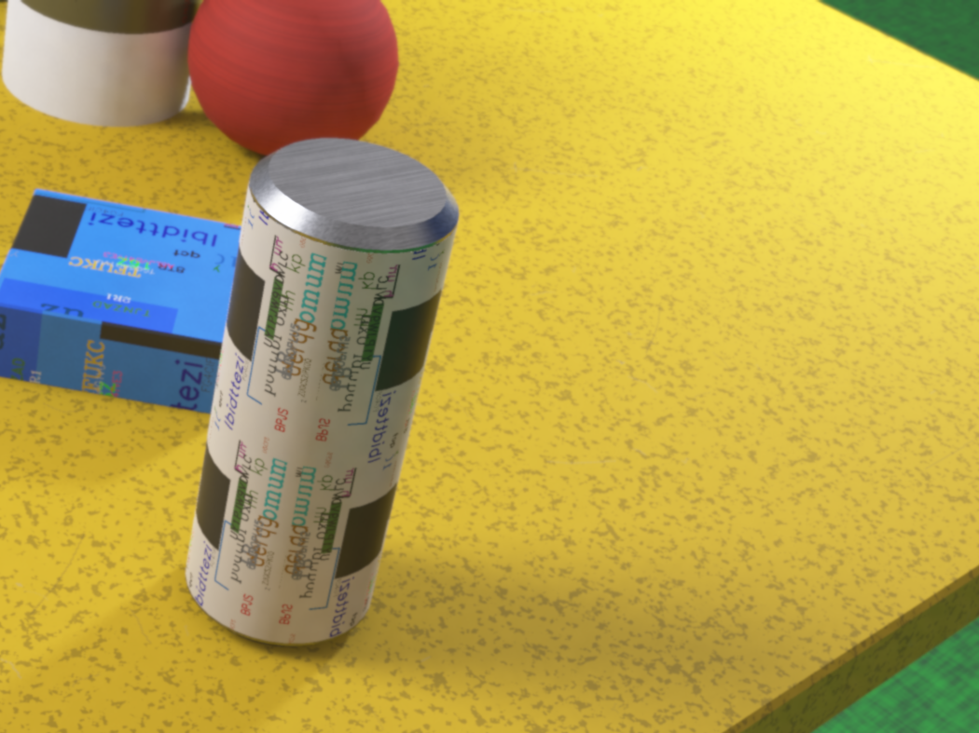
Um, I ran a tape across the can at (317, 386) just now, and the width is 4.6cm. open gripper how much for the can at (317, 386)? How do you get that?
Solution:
Real size ≈ 4.6 cm (your figure)
So the width is 4.6 cm.
